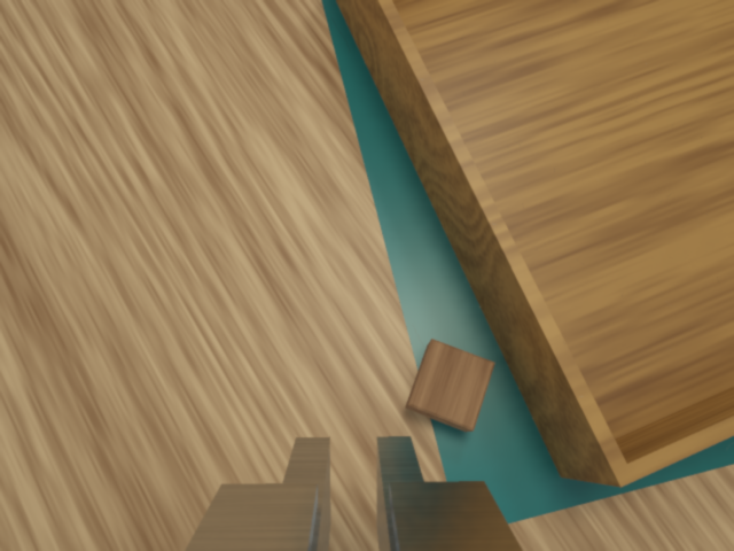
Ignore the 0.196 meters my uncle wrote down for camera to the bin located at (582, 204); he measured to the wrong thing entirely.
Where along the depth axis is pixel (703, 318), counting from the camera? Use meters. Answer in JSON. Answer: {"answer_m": 0.252}
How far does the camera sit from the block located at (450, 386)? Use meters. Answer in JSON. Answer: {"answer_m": 0.226}
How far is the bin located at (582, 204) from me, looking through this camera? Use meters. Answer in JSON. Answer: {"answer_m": 0.268}
